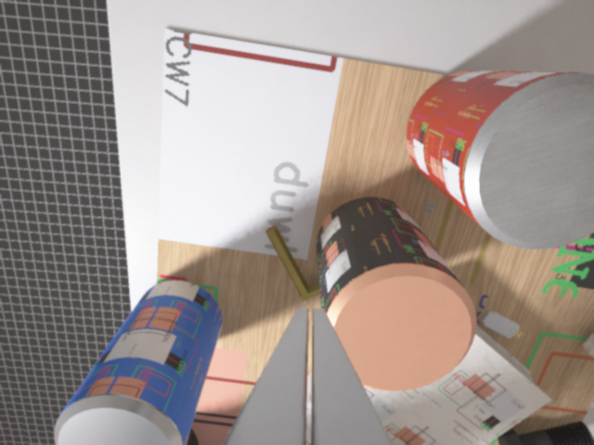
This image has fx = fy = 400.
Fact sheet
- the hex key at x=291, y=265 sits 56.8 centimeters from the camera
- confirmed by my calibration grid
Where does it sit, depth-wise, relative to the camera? You said it's 56.8 centimeters.
